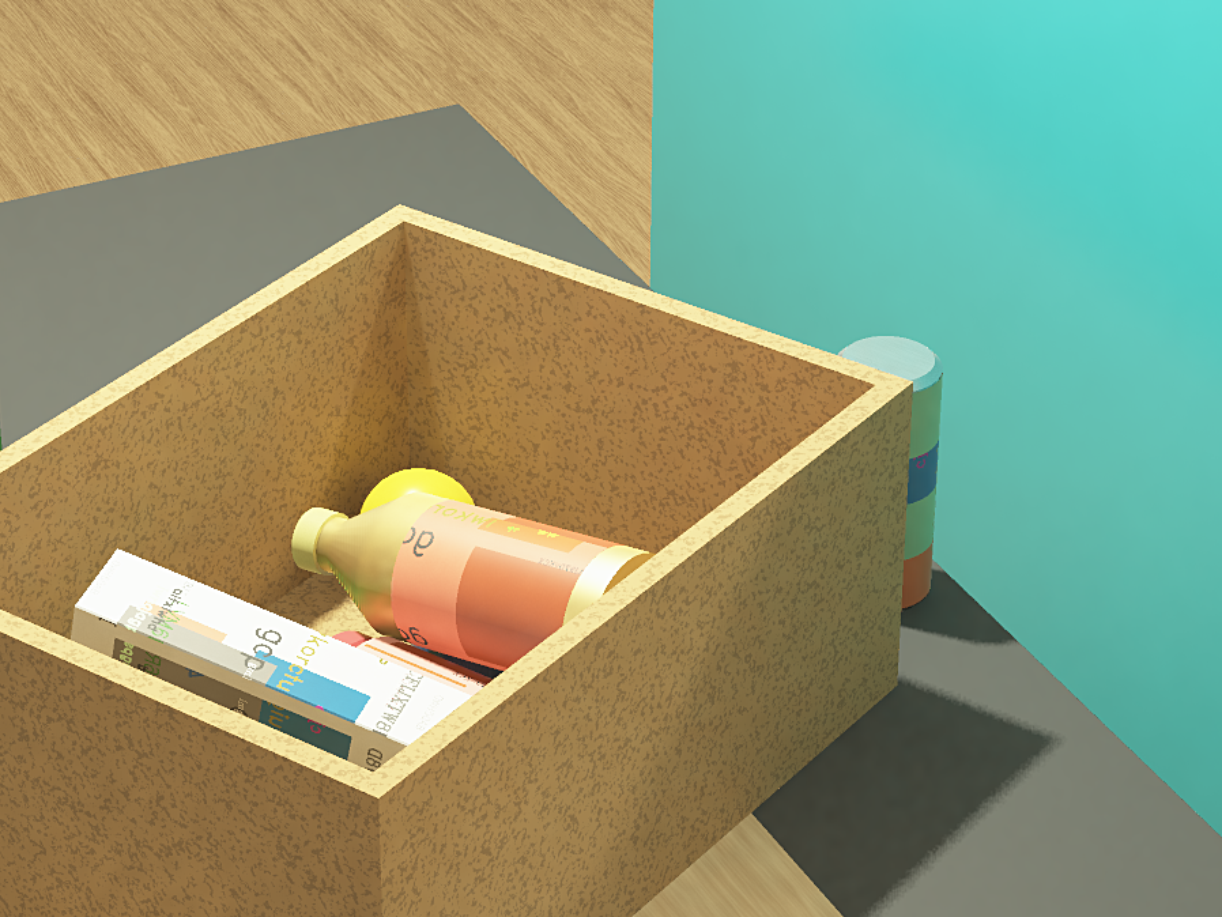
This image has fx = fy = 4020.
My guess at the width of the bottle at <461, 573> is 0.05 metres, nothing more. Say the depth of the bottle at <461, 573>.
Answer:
1.79 metres
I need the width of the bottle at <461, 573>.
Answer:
0.07 metres
